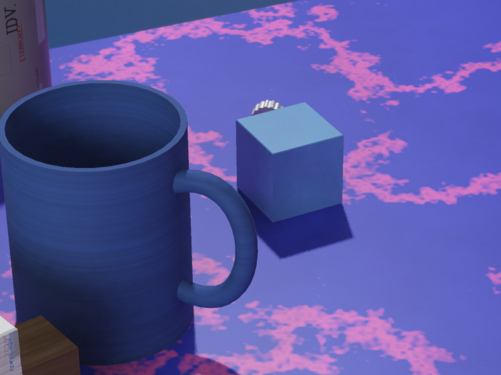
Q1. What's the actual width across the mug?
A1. about 10.7 cm

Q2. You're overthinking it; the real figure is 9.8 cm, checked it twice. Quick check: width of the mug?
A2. 9.8 cm

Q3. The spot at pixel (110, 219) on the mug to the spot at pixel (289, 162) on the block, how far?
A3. about 13.7 cm

